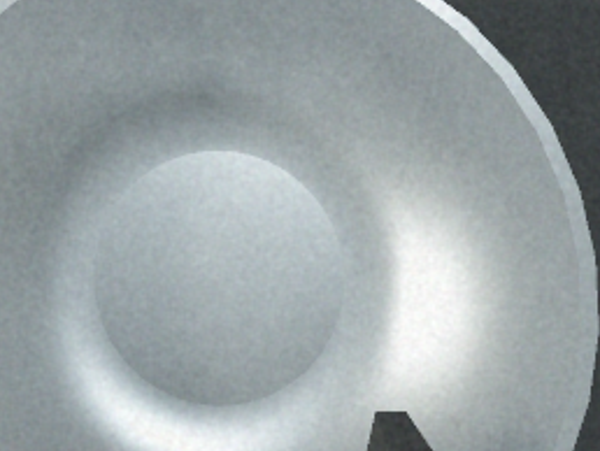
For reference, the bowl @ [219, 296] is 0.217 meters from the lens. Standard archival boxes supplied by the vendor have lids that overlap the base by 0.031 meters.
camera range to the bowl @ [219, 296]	0.217 meters
